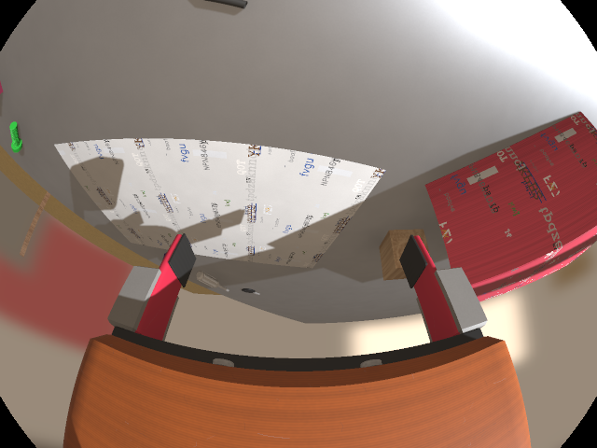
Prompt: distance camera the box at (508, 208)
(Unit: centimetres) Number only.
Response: 9.3

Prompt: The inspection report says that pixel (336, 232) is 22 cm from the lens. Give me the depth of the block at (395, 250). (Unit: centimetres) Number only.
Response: 20

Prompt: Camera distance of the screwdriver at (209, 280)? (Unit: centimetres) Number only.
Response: 36.8

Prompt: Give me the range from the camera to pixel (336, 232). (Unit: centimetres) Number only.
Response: 22

